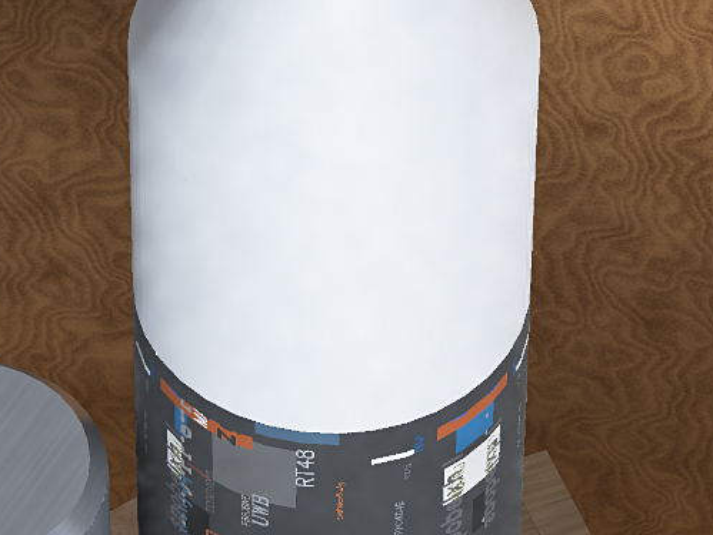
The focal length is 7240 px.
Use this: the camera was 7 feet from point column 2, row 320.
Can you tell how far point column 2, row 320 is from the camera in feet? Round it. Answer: 7
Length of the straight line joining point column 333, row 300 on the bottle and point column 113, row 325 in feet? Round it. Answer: 2
